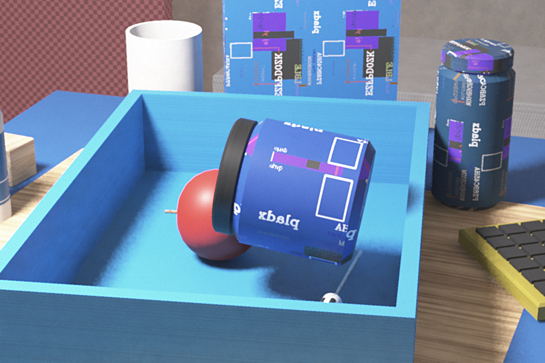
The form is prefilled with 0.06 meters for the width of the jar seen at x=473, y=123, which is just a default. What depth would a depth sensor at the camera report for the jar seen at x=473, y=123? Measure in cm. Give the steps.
Actual span ≈ 6.1 cm
Endpoints: (435, 122), (511, 126)
Apparent span = √((511 - 435)² + (126 - 122)²) = 76 px
Focal length ≈ 1190 px
Depth = focal length · actual span / apparent span = 1190 · 6.1 / 76 = 95.5 cm
